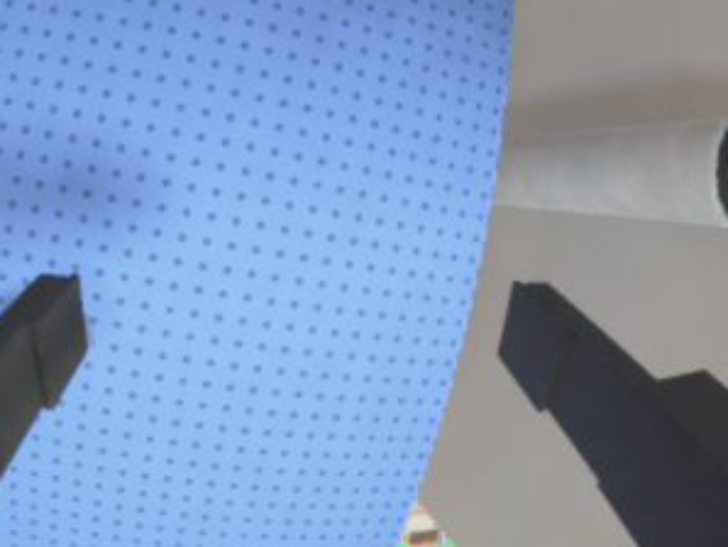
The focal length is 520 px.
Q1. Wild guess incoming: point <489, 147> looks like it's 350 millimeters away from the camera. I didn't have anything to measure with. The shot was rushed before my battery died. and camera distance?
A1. Around 290 millimeters

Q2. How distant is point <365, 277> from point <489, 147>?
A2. Around 103 millimeters

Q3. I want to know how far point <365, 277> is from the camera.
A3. Around 276 millimeters

